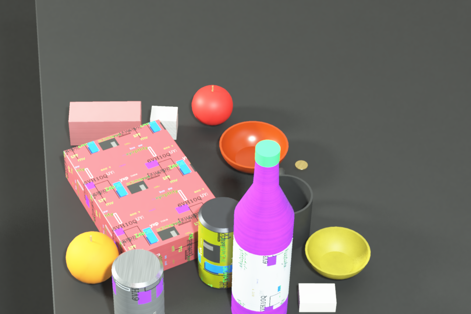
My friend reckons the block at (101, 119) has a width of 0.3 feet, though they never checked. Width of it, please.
0.2 feet.
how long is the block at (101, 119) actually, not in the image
0.4 feet.
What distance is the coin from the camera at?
6.4 feet.
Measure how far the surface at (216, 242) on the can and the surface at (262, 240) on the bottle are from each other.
0.4 feet.
